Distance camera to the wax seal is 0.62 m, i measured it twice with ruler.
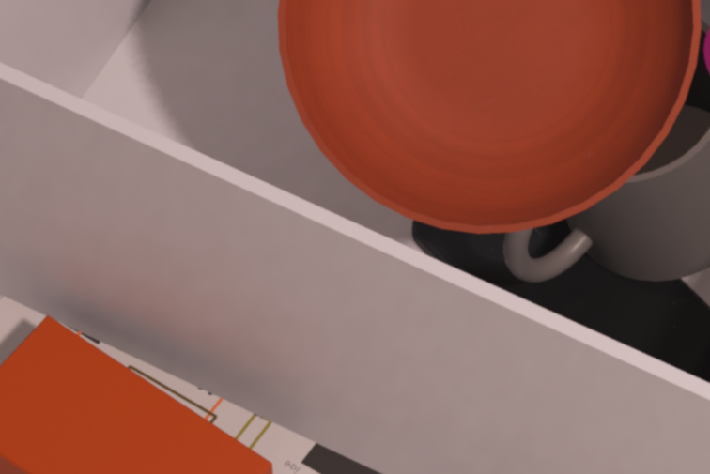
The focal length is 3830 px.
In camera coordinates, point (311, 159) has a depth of 1.66 m.
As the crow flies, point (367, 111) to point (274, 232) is 0.1 m.
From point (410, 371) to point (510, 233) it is 0.09 m.
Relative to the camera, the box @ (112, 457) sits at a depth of 1.56 m.
